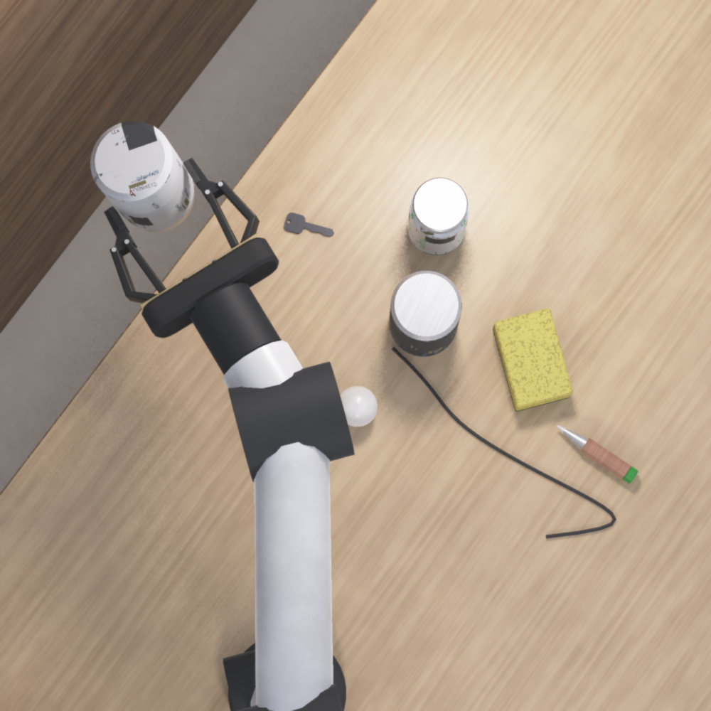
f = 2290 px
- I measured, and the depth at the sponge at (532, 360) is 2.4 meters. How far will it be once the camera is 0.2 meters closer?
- That would be 2.2 meters.
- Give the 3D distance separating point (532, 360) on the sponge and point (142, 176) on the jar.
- It comes to 0.48 meters.
